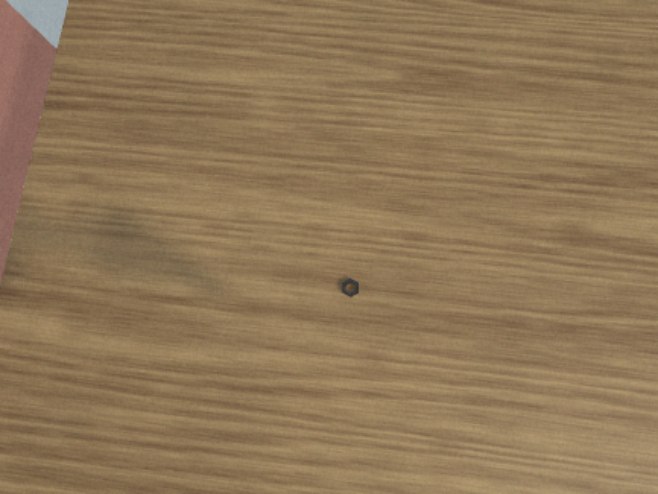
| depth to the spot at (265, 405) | 34 cm |
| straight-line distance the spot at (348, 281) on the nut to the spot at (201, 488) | 15 cm |
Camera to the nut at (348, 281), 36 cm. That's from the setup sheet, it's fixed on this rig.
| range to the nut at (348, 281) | 36 cm |
